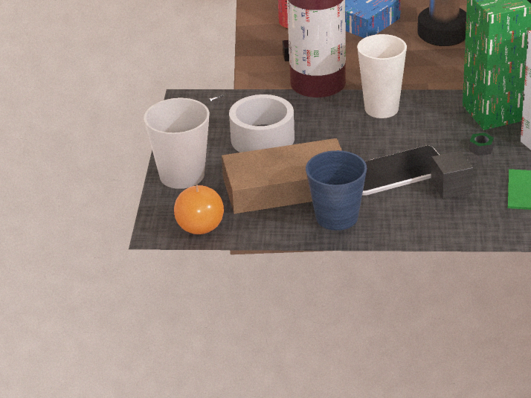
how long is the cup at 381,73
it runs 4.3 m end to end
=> About 0.13 m, going by the photo. Is 4.3 m a typo?
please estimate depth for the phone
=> Its depth is about 1.97 m.
